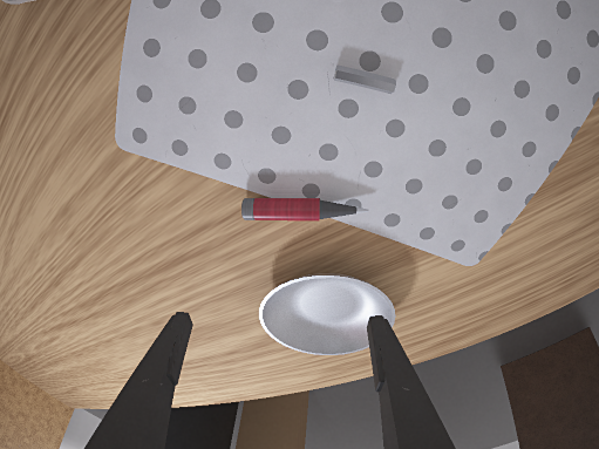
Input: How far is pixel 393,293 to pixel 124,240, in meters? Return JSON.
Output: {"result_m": 0.262}
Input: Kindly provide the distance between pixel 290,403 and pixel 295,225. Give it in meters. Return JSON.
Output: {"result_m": 1.657}
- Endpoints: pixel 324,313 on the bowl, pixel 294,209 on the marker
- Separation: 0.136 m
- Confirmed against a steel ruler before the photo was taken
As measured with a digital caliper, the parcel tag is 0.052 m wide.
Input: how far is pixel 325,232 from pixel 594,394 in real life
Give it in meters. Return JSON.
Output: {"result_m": 1.892}
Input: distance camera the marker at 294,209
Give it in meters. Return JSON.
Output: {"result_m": 0.229}
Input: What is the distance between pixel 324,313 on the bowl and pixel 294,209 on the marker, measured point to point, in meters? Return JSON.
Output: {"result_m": 0.136}
